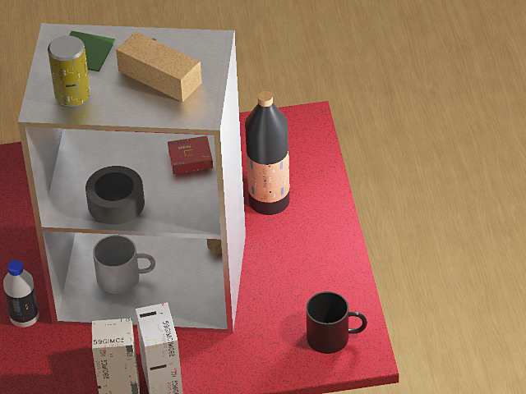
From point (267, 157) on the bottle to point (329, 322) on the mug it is 0.37 meters.
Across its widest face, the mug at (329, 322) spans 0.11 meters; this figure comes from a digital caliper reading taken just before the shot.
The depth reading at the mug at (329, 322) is 3.91 meters.
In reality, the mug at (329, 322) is 0.11 meters wide.
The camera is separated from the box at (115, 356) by 3.66 meters.
